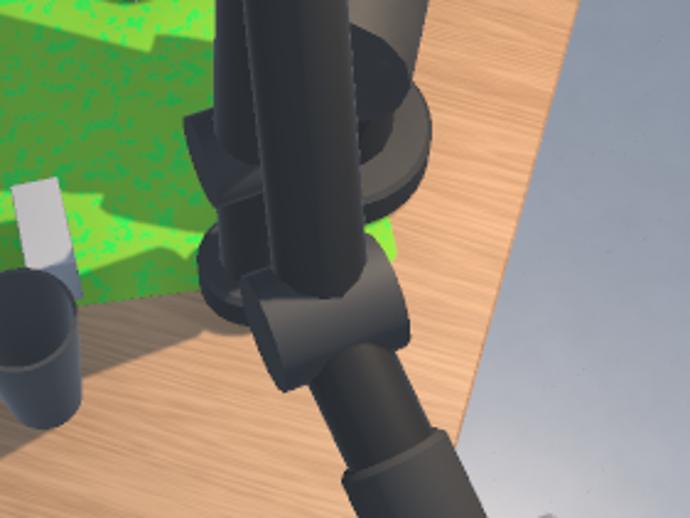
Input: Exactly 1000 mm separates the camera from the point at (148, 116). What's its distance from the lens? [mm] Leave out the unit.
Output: 1000
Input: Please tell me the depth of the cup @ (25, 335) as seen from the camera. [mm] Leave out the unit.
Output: 870
